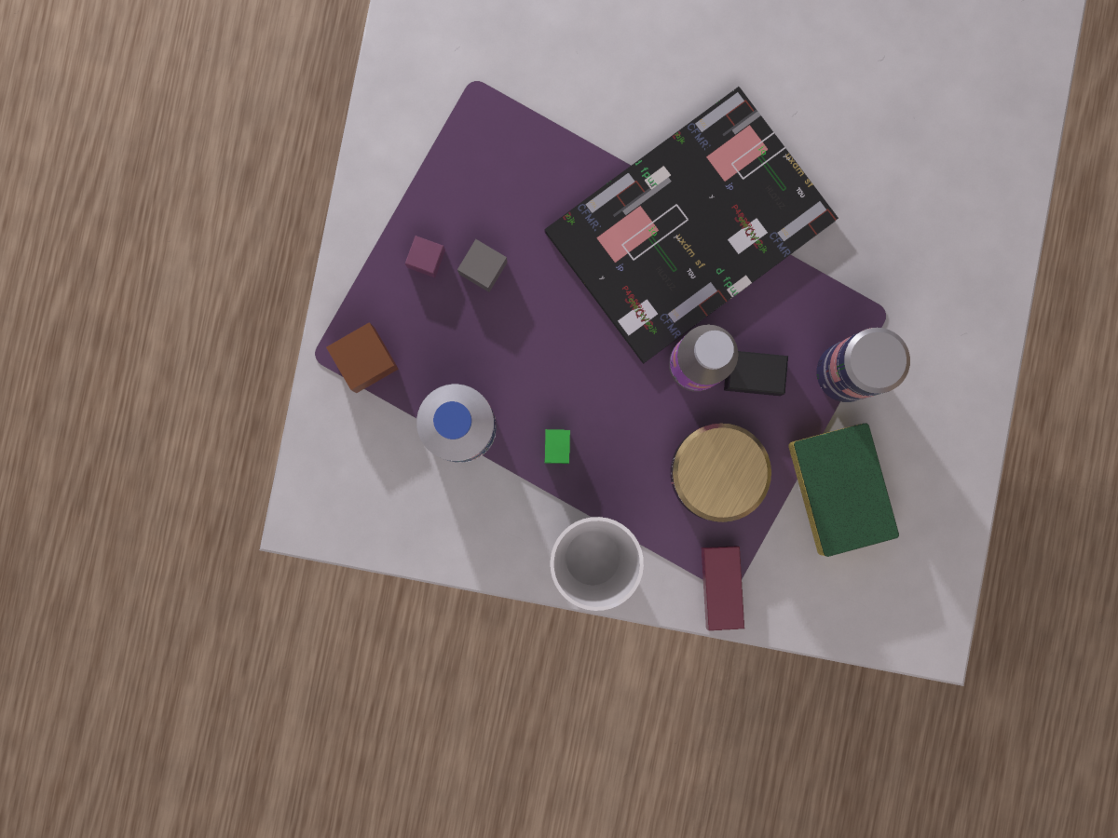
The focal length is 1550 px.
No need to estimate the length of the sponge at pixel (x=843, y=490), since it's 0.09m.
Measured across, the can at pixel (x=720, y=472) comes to 0.08m.
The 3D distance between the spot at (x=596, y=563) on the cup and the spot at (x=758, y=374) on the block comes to 0.19m.
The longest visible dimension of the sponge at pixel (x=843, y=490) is 0.09m.
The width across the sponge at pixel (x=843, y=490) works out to 0.06m.
